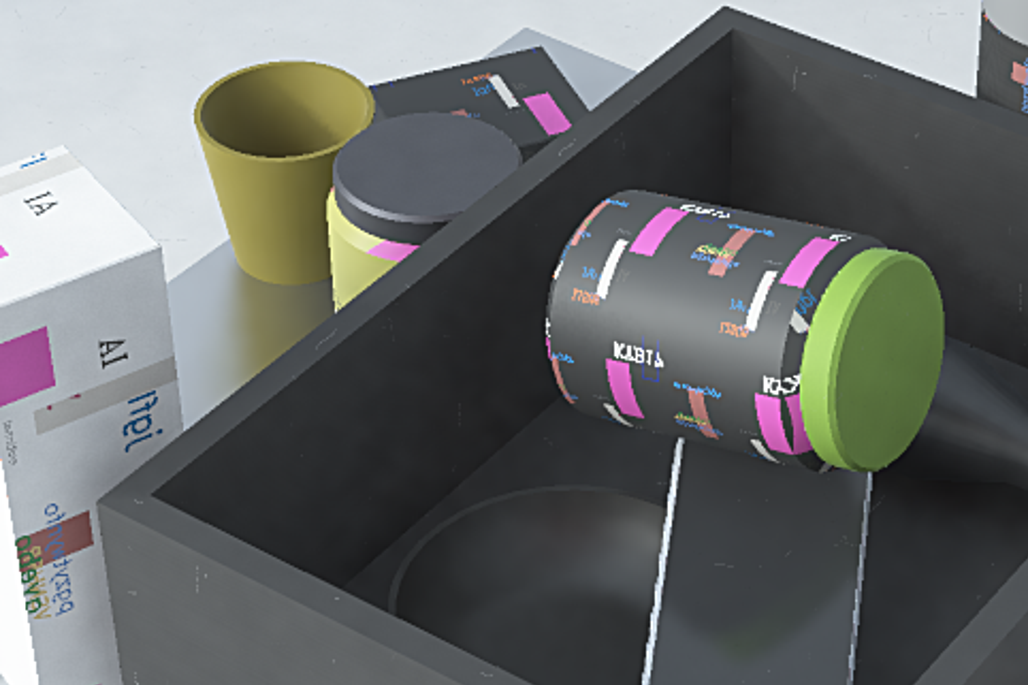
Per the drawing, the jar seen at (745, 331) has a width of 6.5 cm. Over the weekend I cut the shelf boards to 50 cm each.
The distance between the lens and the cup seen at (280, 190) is 104.1 cm.
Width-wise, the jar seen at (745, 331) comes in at 6.5 cm.
